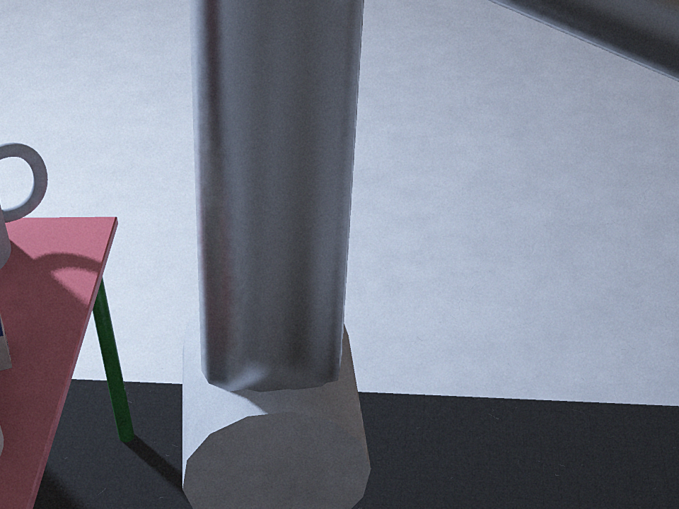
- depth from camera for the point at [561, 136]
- 2531 millimetres
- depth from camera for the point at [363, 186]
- 2410 millimetres
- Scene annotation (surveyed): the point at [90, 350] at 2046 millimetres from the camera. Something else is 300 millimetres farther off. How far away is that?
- 2346 millimetres
